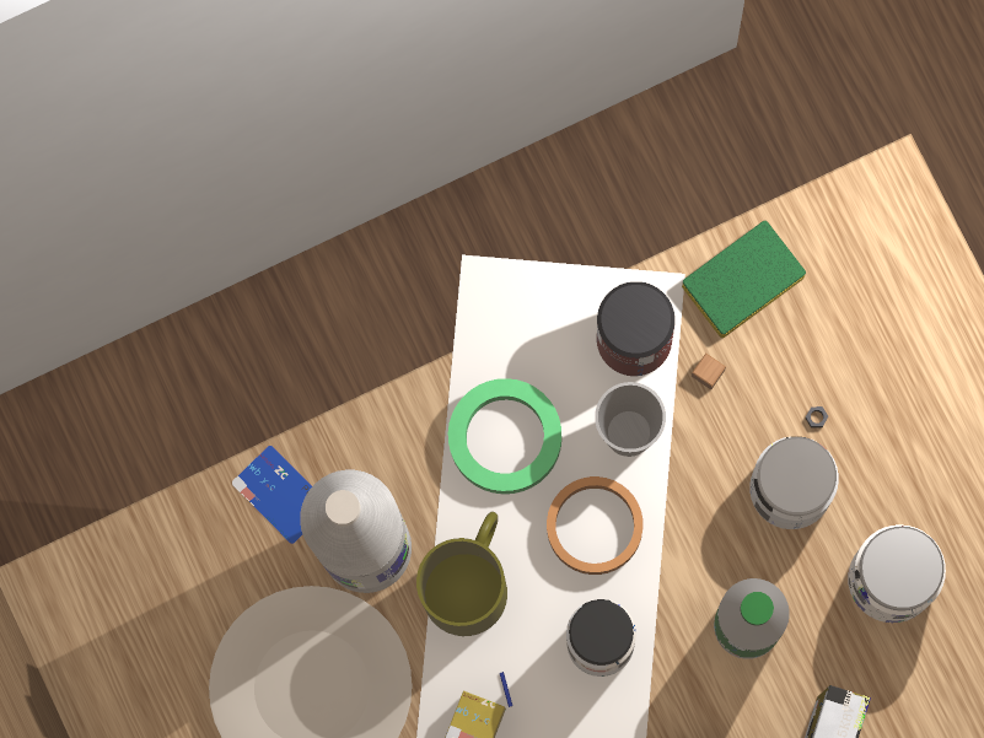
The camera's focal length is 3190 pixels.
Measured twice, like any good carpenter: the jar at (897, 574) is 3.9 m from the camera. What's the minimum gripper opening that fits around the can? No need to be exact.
0.1 m
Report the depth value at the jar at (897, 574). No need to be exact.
3.9 m
